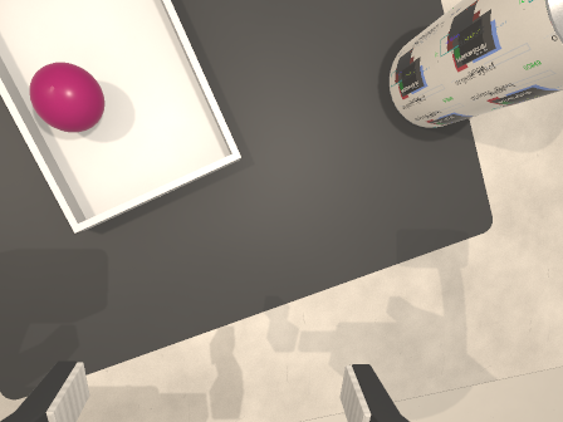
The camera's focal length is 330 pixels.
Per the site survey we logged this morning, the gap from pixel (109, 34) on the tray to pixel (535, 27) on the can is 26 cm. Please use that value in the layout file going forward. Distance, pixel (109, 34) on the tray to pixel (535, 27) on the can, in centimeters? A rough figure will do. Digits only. 26
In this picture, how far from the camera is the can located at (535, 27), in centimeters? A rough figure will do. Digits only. 16
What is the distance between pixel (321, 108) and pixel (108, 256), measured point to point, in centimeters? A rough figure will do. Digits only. 21
